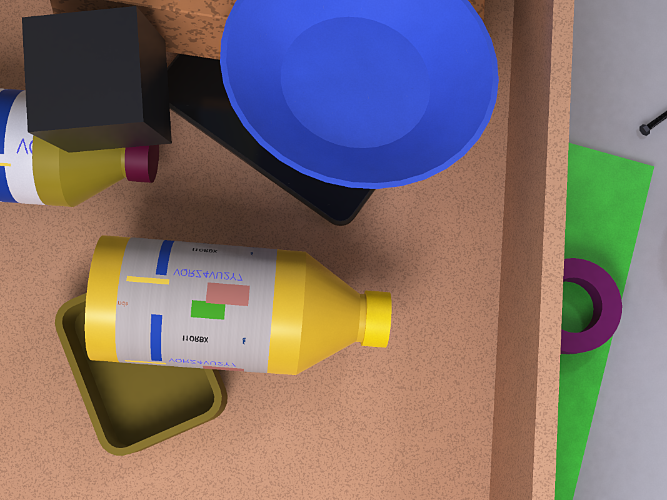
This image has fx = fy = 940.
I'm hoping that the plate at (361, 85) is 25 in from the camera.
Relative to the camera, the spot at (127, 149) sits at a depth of 20.7 in.
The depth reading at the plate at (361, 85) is 19.1 in.
